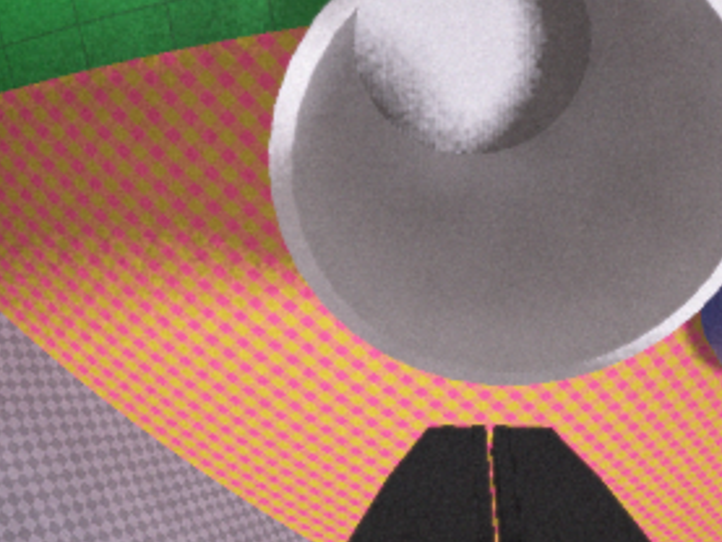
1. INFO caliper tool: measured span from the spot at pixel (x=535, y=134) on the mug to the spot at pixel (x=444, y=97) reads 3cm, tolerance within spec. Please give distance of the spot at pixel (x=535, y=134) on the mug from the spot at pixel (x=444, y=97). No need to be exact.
3cm
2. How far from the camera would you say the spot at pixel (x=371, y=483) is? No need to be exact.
Around 28cm
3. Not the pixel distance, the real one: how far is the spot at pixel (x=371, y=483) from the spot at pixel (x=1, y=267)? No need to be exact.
Around 19cm
